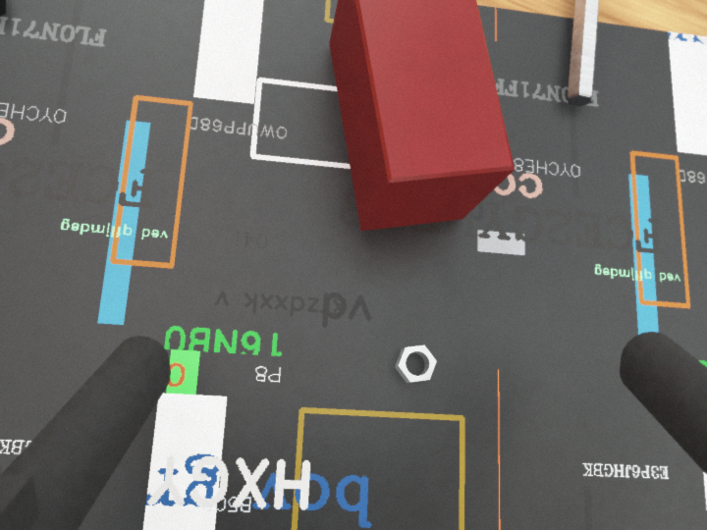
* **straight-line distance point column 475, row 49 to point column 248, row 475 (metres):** 0.125
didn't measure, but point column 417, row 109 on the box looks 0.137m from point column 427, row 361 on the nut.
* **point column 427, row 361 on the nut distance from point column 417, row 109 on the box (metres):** 0.07
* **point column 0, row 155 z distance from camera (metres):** 0.178
